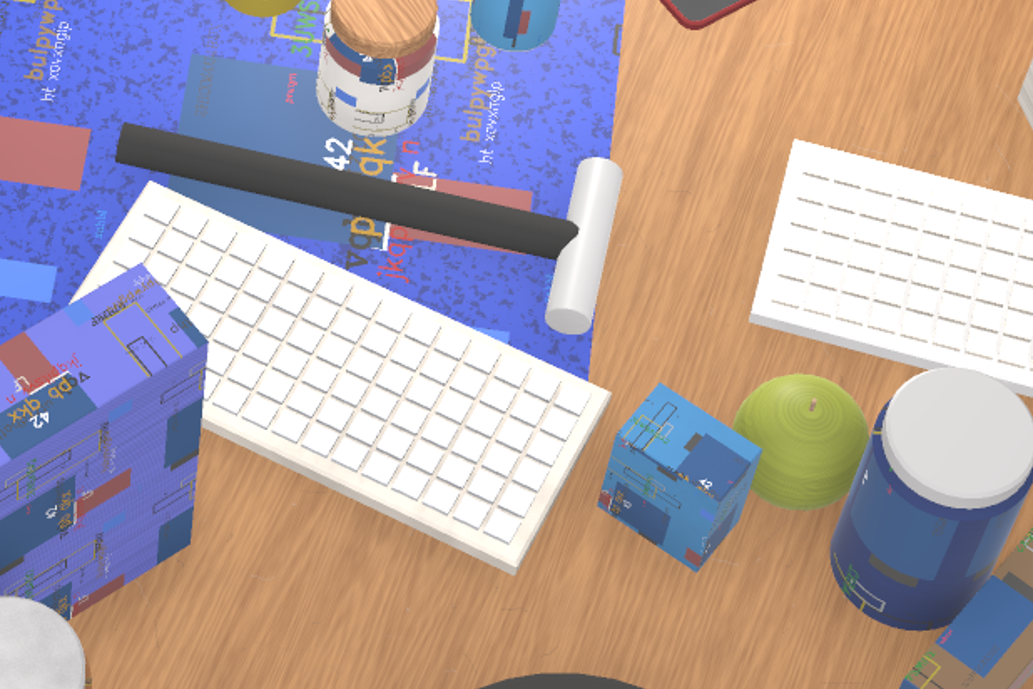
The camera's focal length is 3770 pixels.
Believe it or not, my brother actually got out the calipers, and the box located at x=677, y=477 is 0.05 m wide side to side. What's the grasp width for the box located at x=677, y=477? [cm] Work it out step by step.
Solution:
Physical span ≈ 5.0 cm (as stated)
There's nothing to calculate: the width is 5.0 cm.
